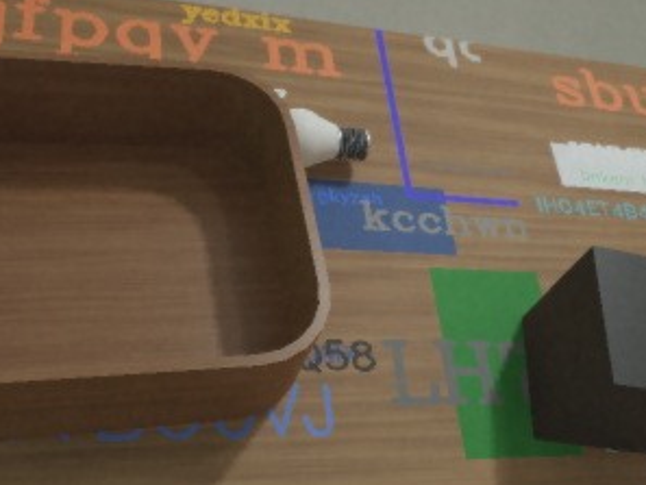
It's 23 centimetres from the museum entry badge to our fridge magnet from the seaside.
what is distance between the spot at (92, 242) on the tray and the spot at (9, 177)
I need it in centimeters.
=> 4 centimetres
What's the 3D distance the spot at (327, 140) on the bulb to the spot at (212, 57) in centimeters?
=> 8 centimetres
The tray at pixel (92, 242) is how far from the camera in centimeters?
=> 29 centimetres
